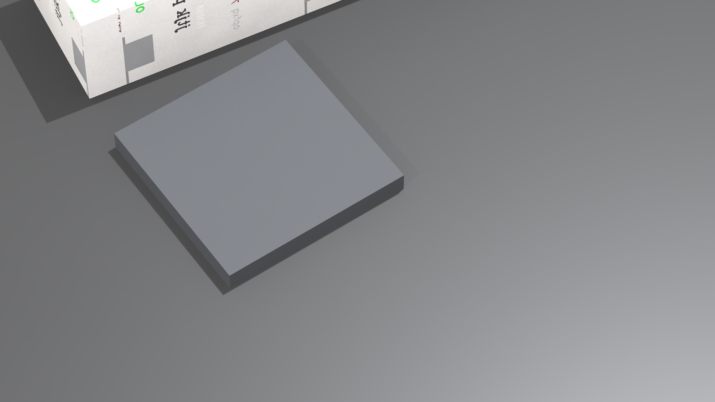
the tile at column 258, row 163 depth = 87.2 cm
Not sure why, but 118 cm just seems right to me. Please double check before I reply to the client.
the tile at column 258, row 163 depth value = 87.2 cm
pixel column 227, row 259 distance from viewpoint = 85.1 cm
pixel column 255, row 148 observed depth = 87.5 cm
